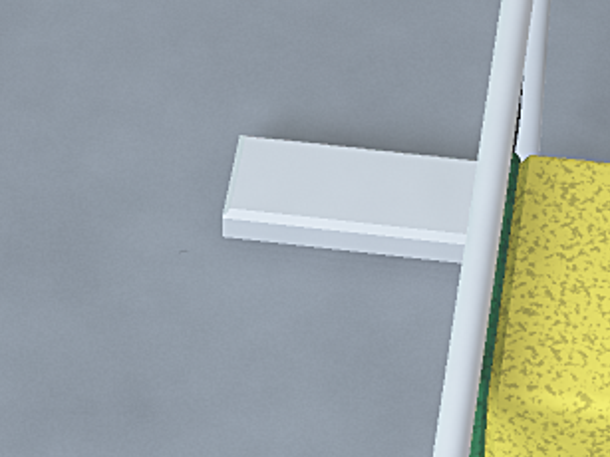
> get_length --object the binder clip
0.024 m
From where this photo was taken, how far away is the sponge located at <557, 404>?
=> Approximately 0.664 m.
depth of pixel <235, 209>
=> Approximately 0.901 m.
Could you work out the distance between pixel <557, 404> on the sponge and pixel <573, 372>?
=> Approximately 0.008 m.
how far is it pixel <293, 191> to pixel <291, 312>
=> Approximately 0.034 m.
